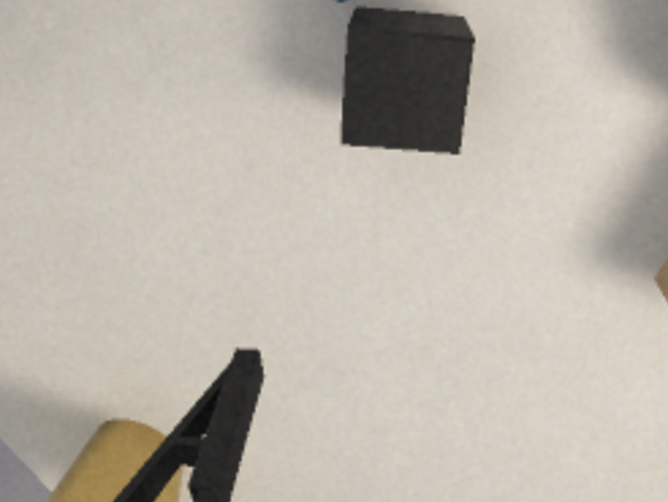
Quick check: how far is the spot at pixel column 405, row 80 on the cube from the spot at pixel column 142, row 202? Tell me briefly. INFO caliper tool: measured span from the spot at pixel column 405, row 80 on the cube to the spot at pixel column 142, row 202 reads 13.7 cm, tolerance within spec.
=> That's given as 13.7 cm.
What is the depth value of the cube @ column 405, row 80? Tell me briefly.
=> Depth: 19.6 cm.
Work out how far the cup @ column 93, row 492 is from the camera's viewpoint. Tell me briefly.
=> That's 29.6 cm.
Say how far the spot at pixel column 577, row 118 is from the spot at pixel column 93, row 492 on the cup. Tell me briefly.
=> I get 28.4 cm.
